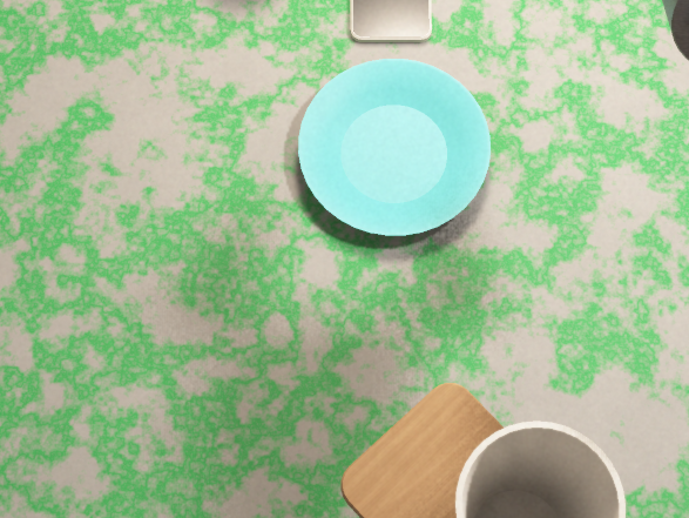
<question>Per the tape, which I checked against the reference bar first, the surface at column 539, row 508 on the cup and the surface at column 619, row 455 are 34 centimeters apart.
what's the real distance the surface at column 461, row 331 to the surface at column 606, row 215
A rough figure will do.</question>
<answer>15 centimeters</answer>
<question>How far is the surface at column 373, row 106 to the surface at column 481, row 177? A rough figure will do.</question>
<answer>11 centimeters</answer>
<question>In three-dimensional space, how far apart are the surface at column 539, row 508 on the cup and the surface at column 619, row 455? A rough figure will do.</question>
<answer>34 centimeters</answer>
